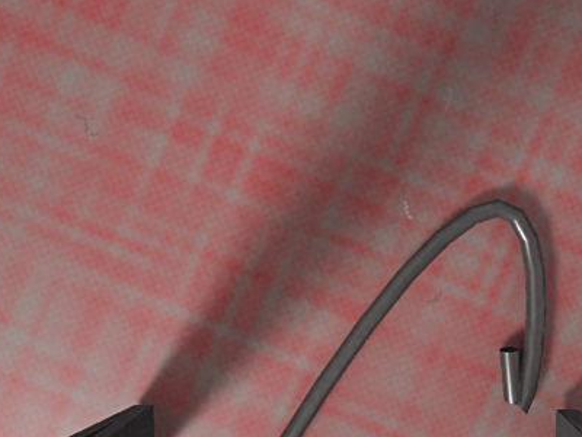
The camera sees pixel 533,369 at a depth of 11 cm.
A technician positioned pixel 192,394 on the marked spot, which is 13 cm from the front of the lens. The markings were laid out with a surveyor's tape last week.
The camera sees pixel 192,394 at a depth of 13 cm.
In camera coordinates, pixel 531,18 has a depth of 12 cm.
